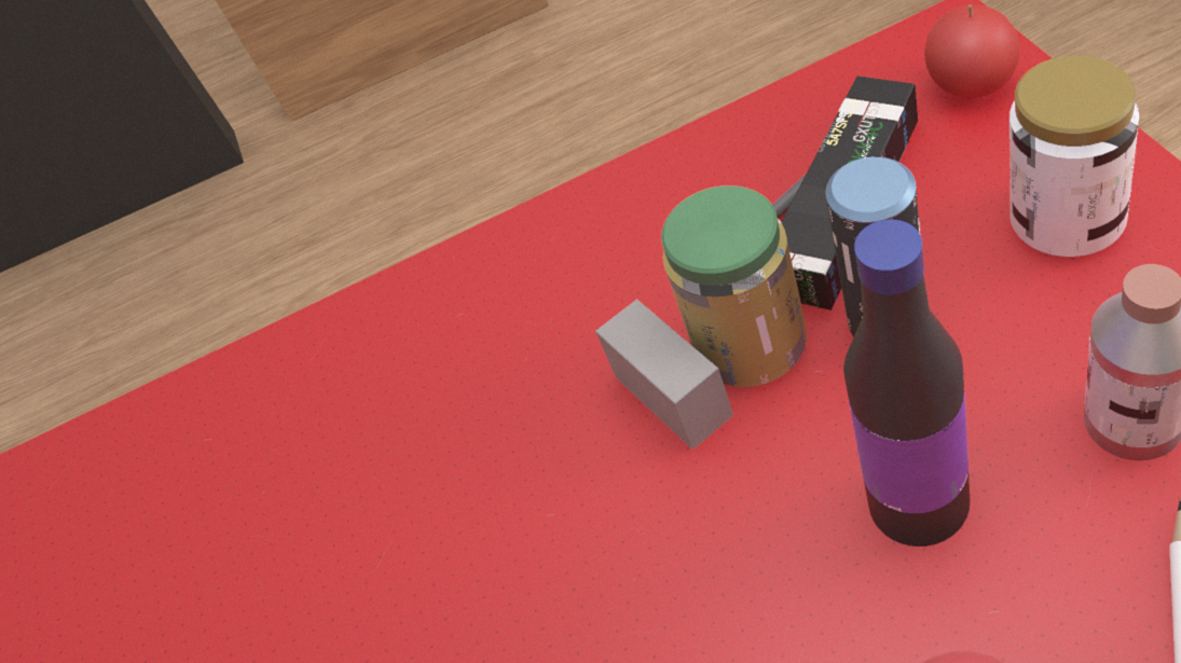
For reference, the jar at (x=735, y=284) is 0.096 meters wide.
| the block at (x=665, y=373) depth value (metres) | 0.922 |
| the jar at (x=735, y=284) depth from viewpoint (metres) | 0.884 |
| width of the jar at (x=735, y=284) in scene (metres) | 0.096 |
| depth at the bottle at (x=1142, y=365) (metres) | 0.791 |
